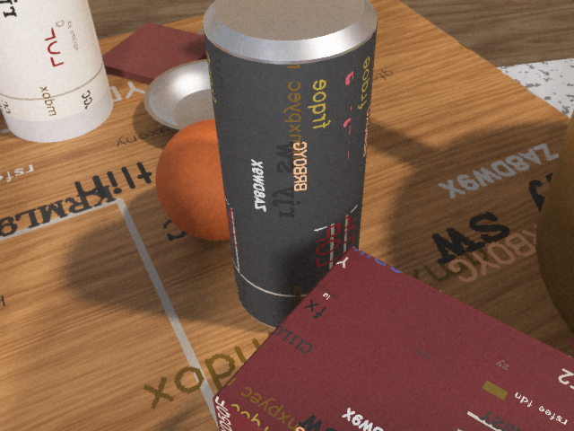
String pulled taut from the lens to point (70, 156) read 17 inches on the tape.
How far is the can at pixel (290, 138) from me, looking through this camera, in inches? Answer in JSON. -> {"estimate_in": 9.1}
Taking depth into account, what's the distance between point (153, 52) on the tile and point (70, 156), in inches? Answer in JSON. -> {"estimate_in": 5.3}
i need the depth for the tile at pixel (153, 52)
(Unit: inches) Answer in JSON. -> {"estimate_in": 20.4}
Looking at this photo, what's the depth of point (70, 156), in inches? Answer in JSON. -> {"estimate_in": 17}
